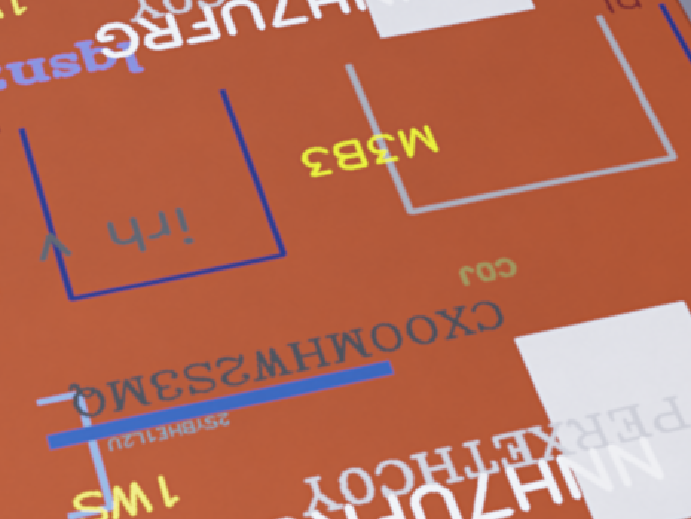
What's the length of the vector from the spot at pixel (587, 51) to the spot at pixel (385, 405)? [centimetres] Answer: 7.9 centimeters
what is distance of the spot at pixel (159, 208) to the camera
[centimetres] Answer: 39.6 centimeters
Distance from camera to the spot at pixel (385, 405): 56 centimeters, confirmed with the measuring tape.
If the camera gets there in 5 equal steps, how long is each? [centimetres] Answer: 11.2 centimeters
